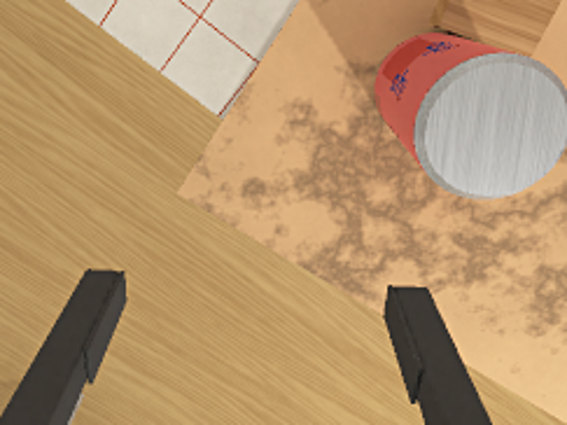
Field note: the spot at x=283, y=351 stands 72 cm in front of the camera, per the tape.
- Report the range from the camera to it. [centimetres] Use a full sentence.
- Along the camera's viewing axis, the spot at x=283, y=351 is 72 cm out.
